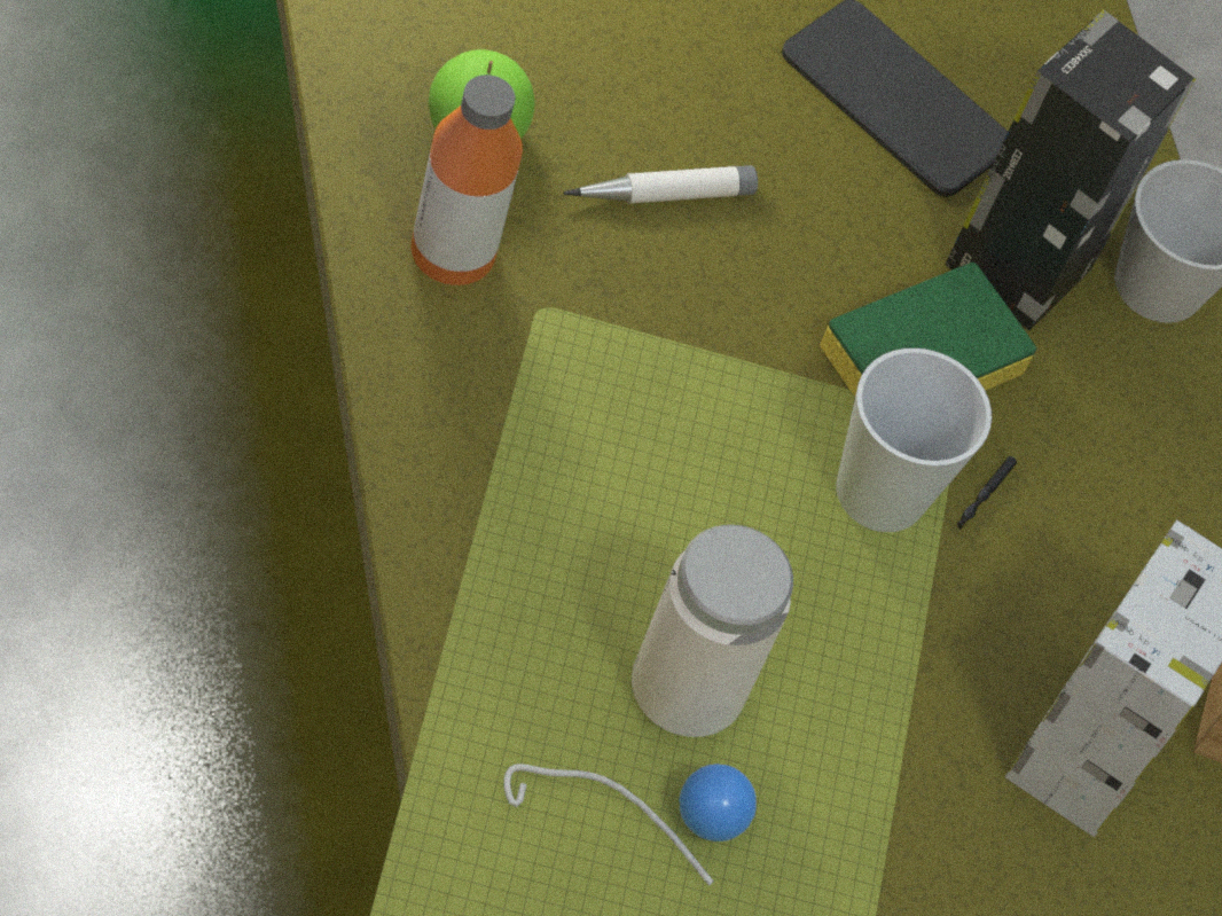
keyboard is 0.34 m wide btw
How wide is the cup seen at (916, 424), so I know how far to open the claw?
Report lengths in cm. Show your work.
Distance ≈ 176.0 cm
Endpoints: (841, 504), (960, 364)
Size in pixels = √((960 − 841)² + (504 − 364)²) = 184 px
Focal length ≈ 2970 px
True size = distance × size in pixels ÷ focal length = 176.0 × 184 ÷ 2970 = 10.9 cm
